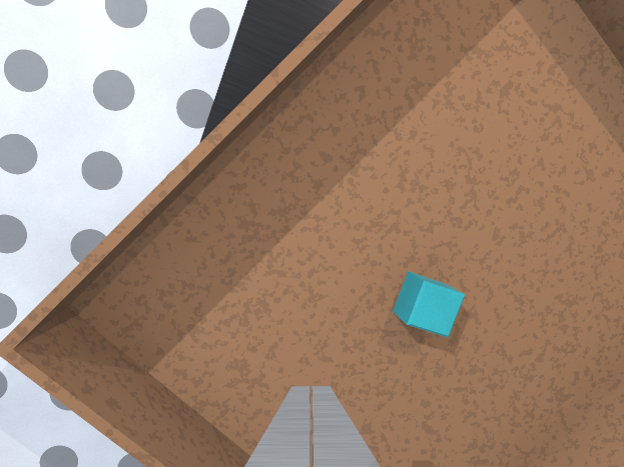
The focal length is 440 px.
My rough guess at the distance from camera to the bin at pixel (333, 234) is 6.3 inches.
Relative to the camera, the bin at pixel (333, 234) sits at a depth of 9.2 inches.
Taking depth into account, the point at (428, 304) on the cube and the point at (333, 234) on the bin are 2.4 inches apart.
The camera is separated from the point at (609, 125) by 9.8 inches.
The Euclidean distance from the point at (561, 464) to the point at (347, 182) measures 8.1 inches.
